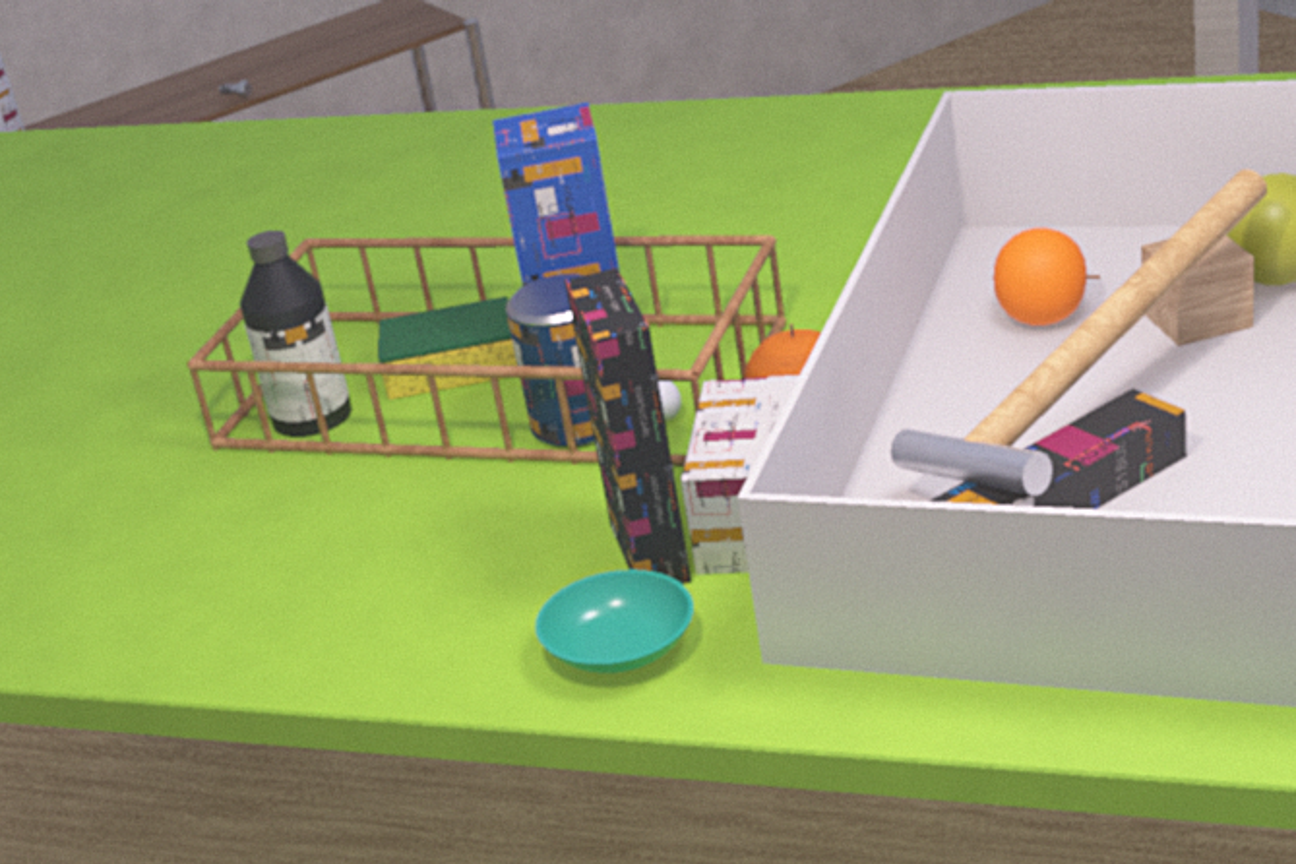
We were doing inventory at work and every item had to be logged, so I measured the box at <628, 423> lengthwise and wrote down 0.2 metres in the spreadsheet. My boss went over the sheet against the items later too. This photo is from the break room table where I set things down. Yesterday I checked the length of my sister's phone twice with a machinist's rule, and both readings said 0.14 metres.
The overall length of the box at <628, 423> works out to 0.2 metres.
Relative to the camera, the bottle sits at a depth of 1.64 metres.
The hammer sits 1.4 metres from the camera.
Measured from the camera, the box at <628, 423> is 1.34 metres away.
